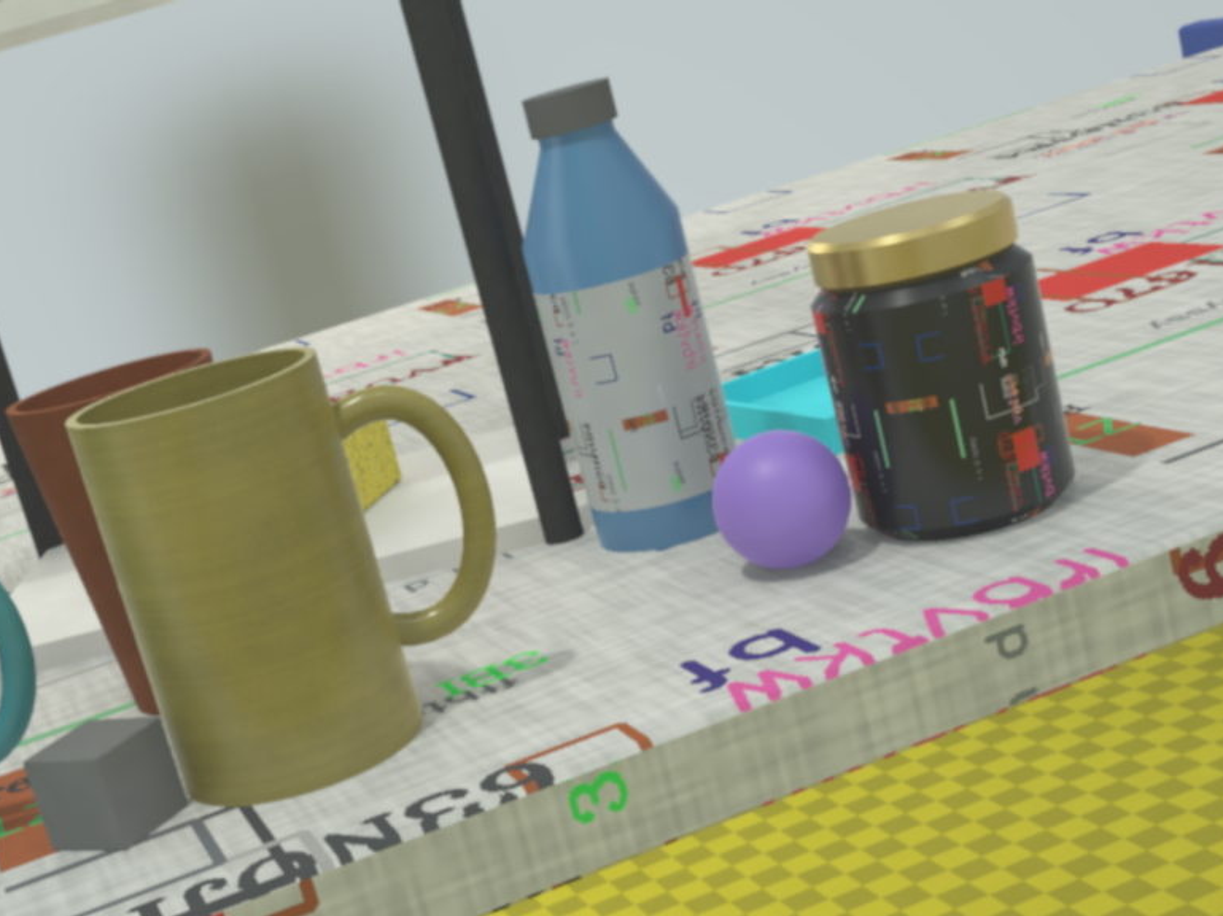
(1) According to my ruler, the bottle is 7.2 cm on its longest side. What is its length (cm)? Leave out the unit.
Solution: 7.2
